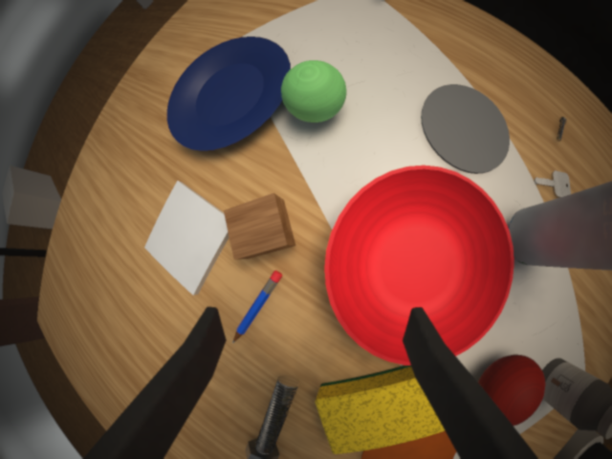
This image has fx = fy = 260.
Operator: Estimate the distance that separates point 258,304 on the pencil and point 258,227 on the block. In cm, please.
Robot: ~7 centimeters
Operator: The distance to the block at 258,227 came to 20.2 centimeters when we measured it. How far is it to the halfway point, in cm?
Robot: 10.1 centimeters
